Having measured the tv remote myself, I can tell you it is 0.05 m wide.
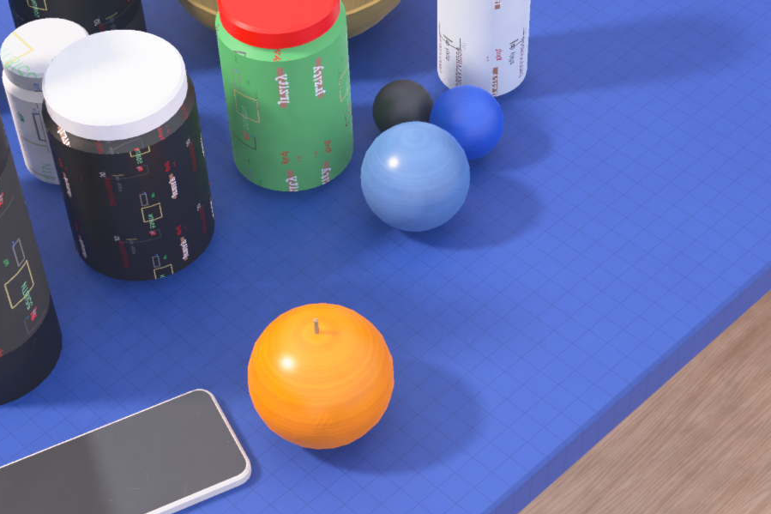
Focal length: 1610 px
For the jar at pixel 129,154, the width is 0.09 m.
